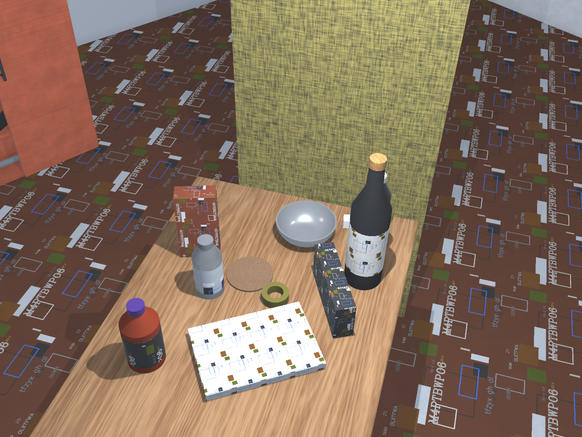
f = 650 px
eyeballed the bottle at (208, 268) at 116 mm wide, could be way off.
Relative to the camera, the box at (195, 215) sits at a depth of 1290 mm.
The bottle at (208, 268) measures 55 mm across.
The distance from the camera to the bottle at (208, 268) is 1223 mm.
